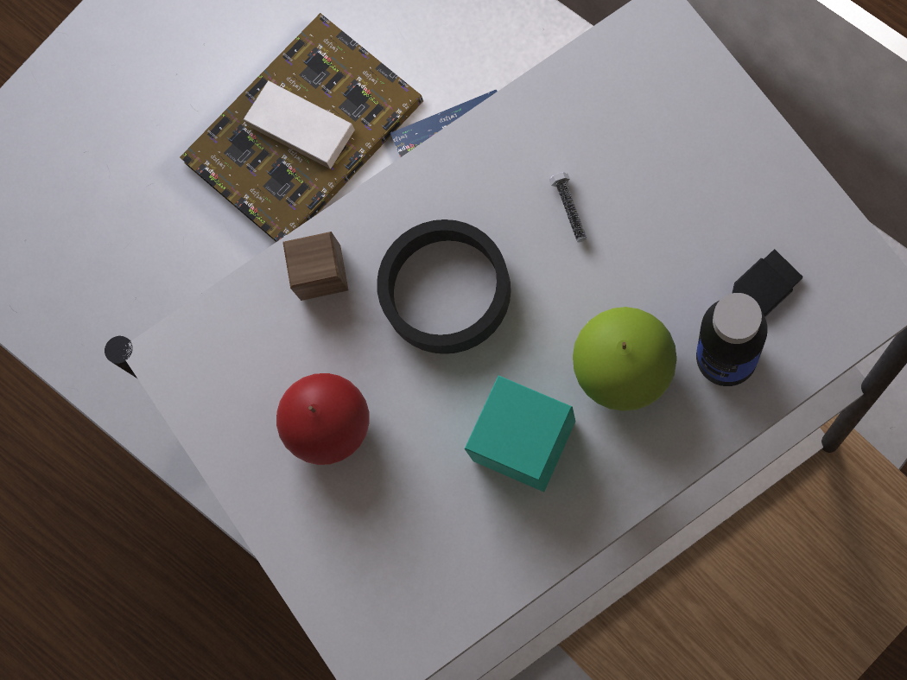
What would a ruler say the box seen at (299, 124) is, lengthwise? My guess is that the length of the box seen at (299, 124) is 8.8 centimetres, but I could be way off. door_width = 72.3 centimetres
Around 11.9 centimetres long.
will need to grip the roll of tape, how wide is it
9.1 centimetres wide.
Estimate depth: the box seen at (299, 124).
163.5 centimetres or so.
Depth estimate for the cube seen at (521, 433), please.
Approximately 93.6 centimetres.
